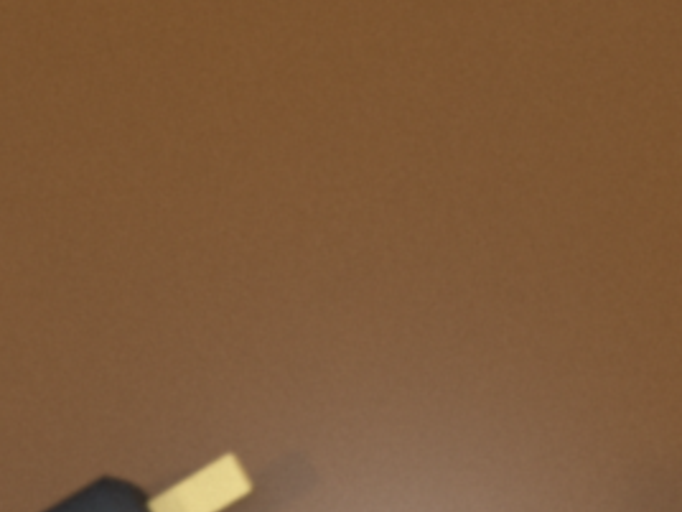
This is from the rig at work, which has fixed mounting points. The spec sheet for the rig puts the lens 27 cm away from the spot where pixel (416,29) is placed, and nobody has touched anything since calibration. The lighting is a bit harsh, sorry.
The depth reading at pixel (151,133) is 26.9 cm.
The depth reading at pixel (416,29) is 27 cm.
